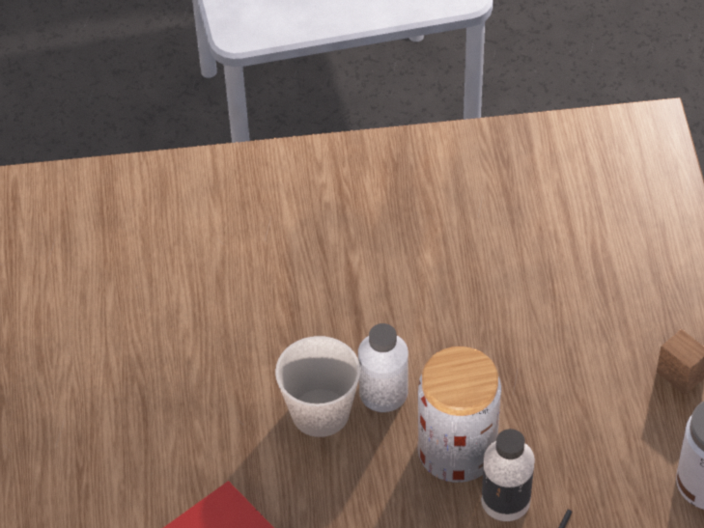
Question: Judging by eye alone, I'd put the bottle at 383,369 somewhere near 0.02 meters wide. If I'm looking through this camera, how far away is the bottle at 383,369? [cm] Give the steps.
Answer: Physical size ≈ 5.2 cm
Opposite edges: (360, 367), (408, 367)
Size in the image = 408 − 360 = 48 px
Focal length ≈ 2050 px
Distance = focal length × physical size / size in the image = 2050 × 5.2 / 48 = 222.1 cm
